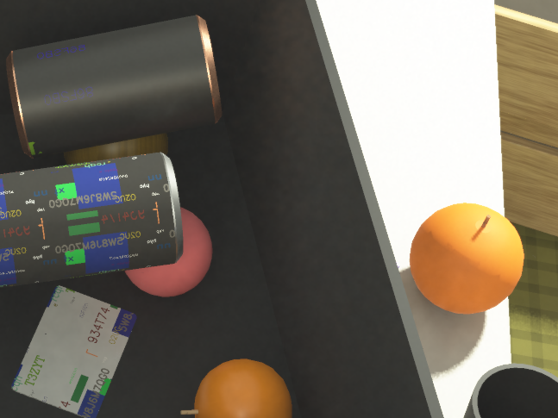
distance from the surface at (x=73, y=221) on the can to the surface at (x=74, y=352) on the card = 103 millimetres
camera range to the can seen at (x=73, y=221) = 1125 millimetres
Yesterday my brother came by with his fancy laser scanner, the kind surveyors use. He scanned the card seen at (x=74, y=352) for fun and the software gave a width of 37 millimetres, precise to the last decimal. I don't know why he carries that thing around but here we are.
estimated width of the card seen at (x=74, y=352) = 37 millimetres
